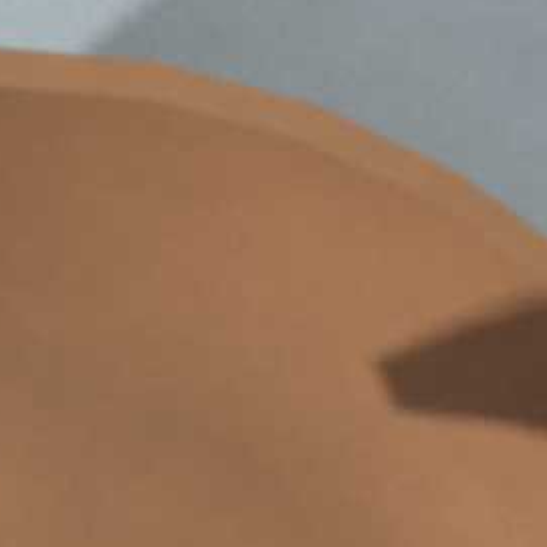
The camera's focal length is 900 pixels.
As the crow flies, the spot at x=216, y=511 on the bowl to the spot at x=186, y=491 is 0.2 inches.
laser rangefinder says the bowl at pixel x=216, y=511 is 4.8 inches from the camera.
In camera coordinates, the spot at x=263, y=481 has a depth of 4.8 inches.
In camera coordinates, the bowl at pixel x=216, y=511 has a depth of 4.8 inches.
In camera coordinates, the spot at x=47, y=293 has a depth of 4.3 inches.
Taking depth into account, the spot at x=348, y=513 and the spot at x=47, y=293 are 2 inches apart.
